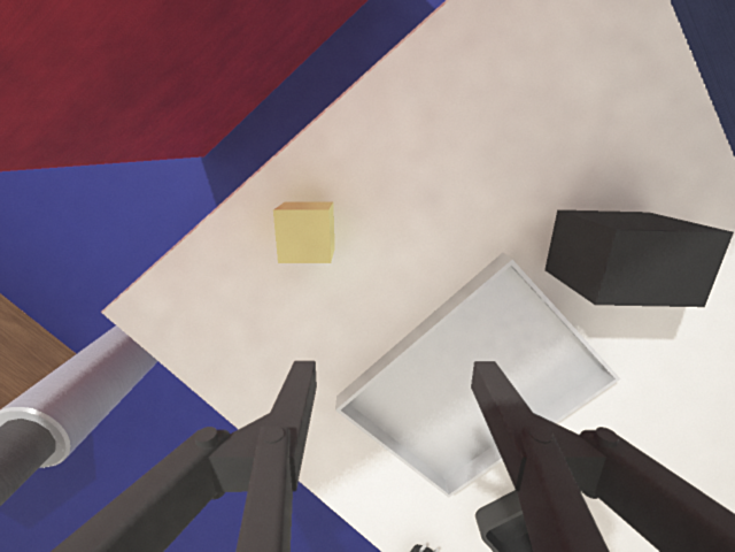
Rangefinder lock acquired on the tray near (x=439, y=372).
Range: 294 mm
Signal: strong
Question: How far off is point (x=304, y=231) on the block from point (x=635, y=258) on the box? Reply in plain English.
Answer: 190 mm

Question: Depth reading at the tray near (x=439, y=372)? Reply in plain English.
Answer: It's 294 mm away.

